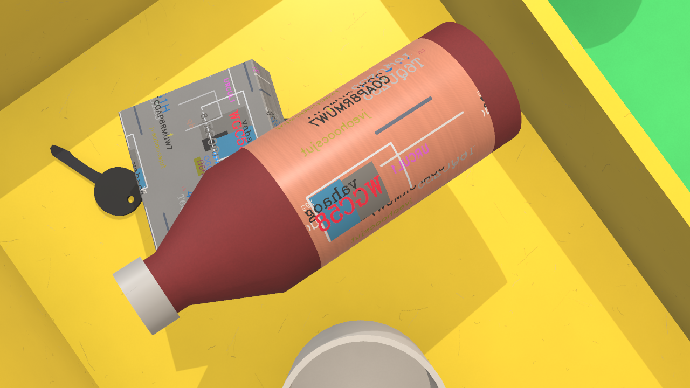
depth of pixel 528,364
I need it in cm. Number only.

50

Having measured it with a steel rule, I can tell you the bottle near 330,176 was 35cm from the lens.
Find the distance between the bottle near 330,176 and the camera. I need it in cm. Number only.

35

